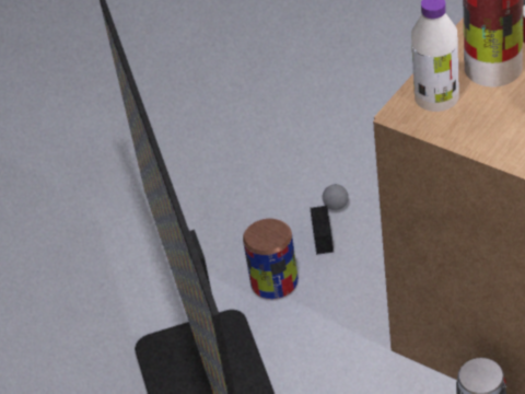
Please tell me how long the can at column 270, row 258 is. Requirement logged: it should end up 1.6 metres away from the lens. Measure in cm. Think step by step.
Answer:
Distance from the camera ≈ 216.5 cm
Edge pixels: (264, 219), (277, 297)
Size in pixels = sqrt((277 - 264)^2 + (297 - 219)^2) = 79 px
Focal length ≈ 1430 px
True size = distance from the camera * size in pixels / focal length = 216.5 * 79 / 1430 = 12.0 cm
